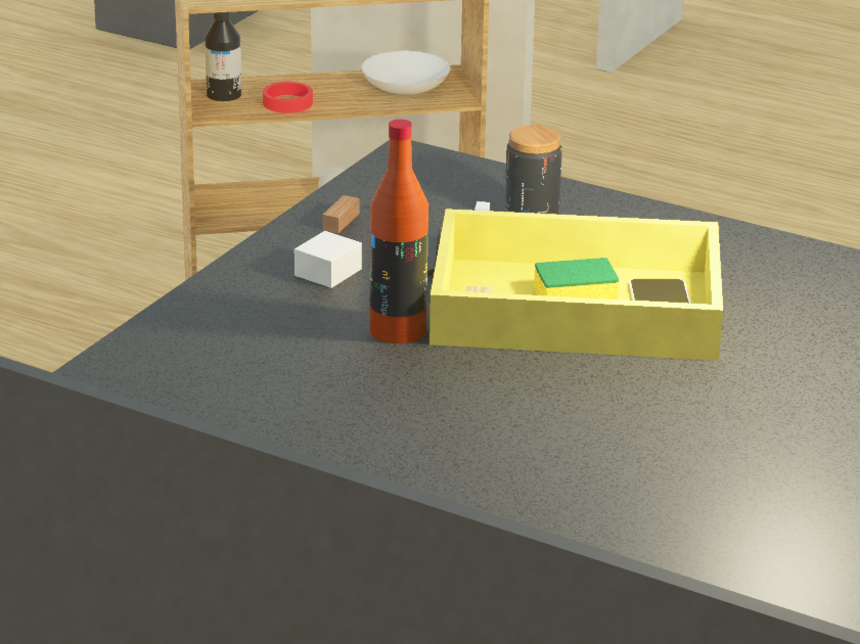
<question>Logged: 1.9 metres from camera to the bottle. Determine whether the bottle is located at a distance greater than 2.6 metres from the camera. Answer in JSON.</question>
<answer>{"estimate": false}</answer>
